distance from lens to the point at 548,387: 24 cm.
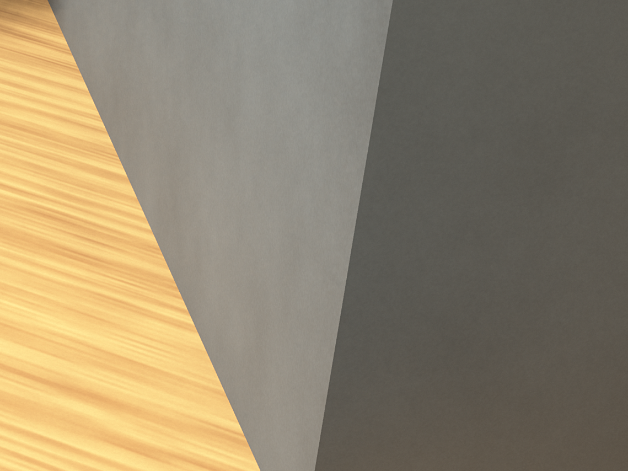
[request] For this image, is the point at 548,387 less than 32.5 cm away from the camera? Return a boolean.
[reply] True
